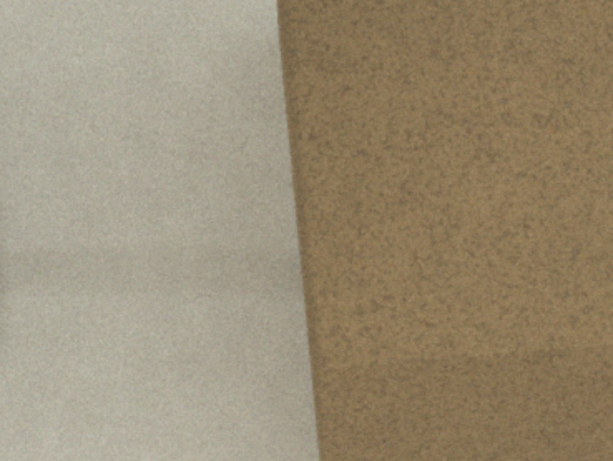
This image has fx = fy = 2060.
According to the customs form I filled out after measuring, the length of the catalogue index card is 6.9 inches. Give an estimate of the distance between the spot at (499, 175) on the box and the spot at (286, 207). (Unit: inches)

Looks like 3.6 inches.

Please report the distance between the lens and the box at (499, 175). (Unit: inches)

Depth: 15.8 inches.

